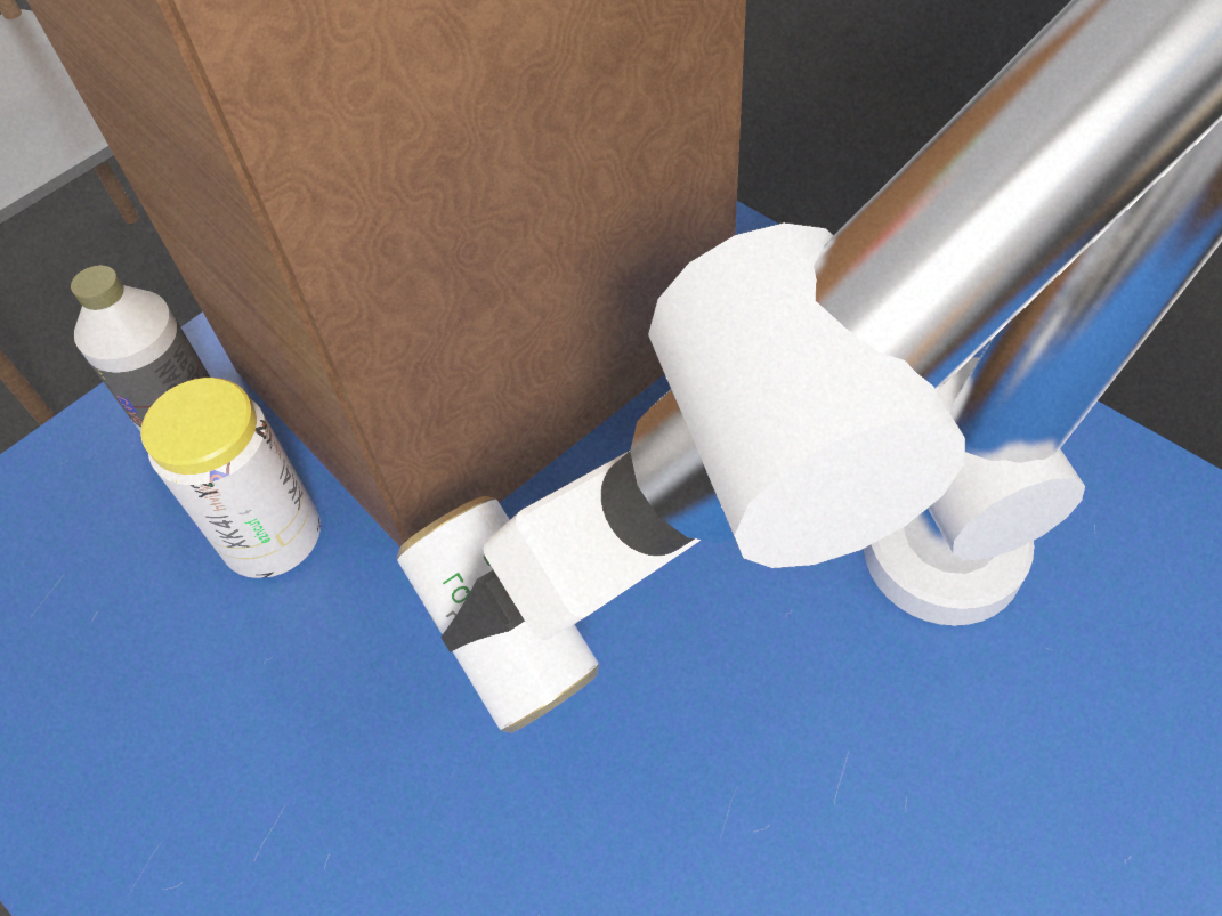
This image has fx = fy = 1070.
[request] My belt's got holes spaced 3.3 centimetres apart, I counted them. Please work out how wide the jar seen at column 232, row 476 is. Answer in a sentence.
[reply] It's about 7 centimetres across.
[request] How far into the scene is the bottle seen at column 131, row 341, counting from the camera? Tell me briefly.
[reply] Close to 75.6 centimetres.
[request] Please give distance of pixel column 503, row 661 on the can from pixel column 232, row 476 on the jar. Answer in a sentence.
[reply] That's roughly 22.2 centimetres.
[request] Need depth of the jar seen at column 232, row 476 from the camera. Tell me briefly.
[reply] About 66.5 centimetres from the camera.
